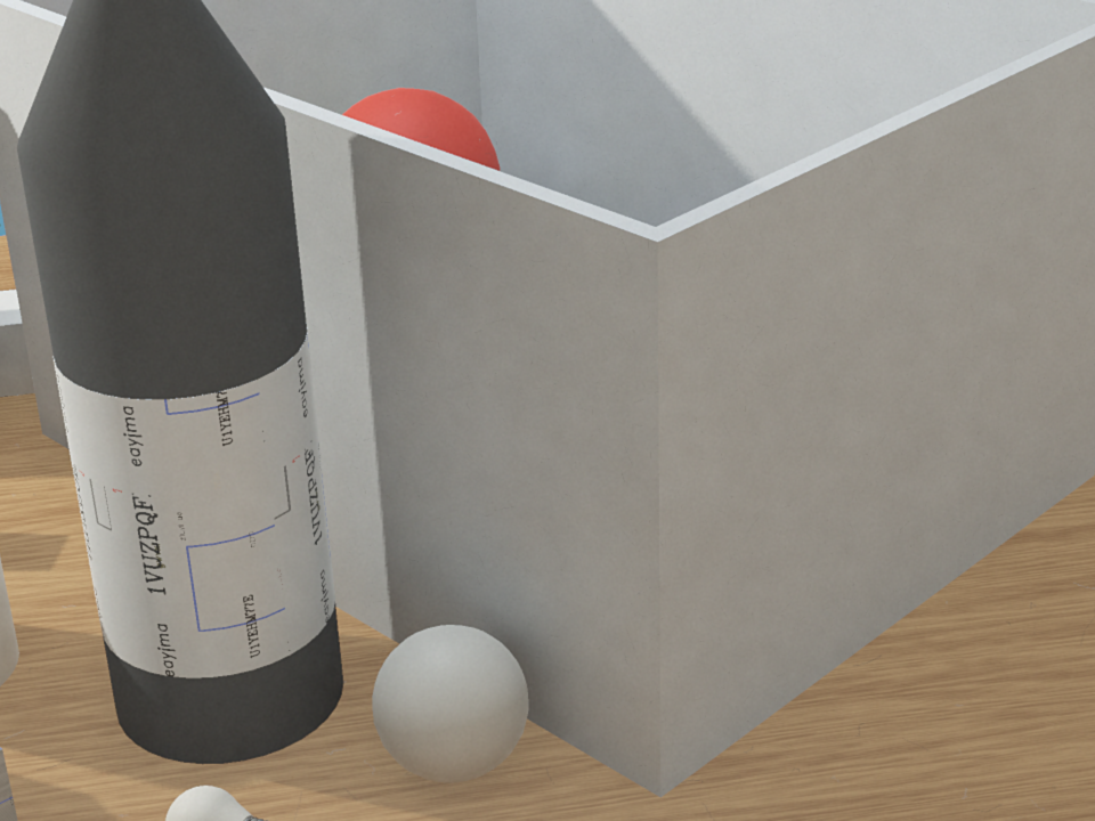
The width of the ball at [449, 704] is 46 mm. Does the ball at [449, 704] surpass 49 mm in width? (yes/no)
no
